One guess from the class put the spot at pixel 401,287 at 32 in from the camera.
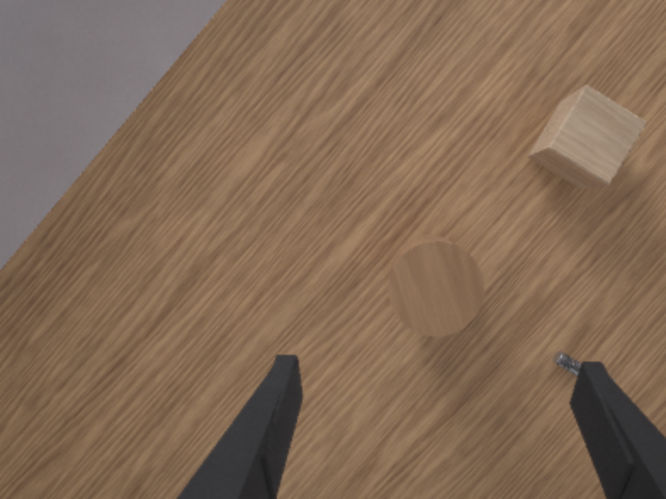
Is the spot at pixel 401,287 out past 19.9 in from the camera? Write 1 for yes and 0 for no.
0

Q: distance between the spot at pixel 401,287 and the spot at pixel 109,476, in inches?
10.5 in.

